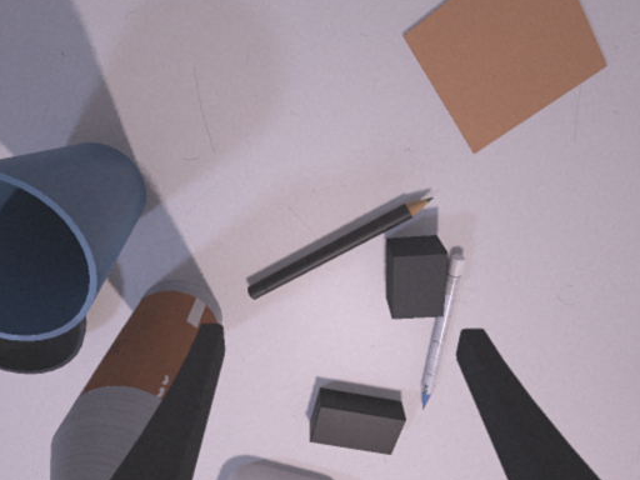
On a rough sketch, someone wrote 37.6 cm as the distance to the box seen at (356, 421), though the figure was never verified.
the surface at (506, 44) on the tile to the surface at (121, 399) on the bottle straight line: 26.9 cm.
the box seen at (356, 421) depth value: 33.4 cm.
